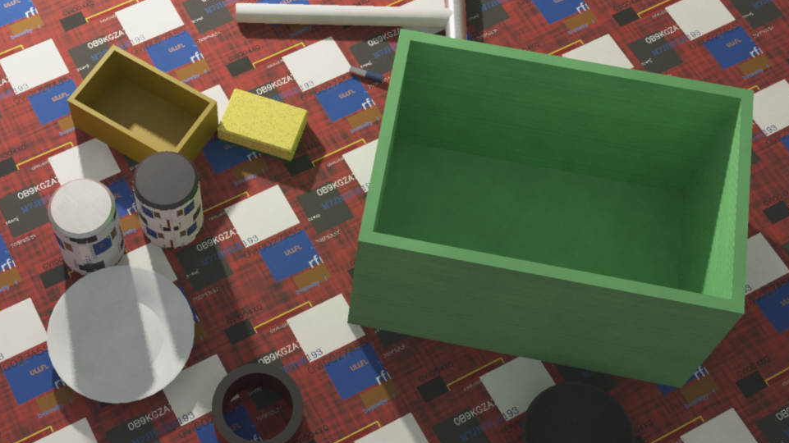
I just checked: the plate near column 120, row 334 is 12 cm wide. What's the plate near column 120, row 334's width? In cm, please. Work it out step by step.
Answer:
True size ≈ 12.0 cm (your figure)
Answer: 12.0 cm
